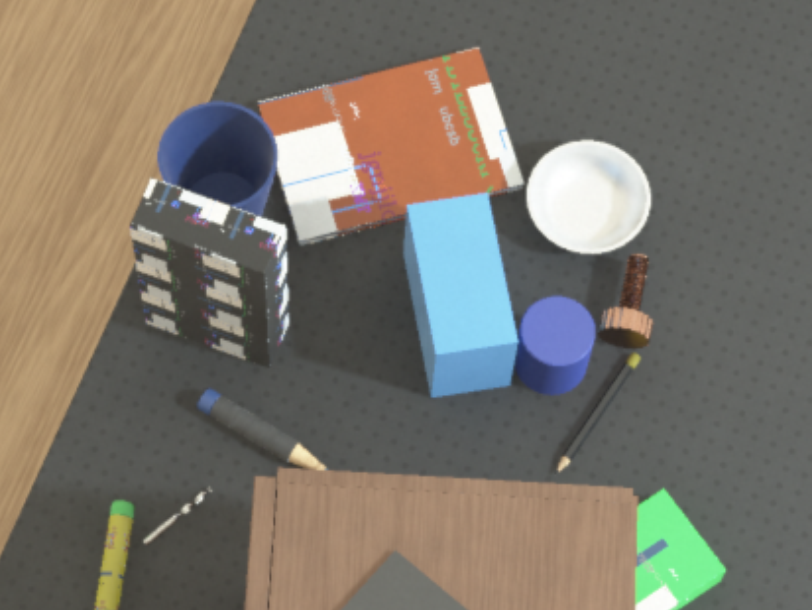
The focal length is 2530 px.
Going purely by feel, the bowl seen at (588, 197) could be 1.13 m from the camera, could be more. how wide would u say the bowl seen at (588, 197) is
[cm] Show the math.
Depth ≈ 189.2 cm
Endpoints: (527, 197), (649, 197)
Apparent size = 649 - 527 = 122 px
Actual size = depth × apparent size / focal length = 189.2 × 122 / 2530 = 9.1 cm
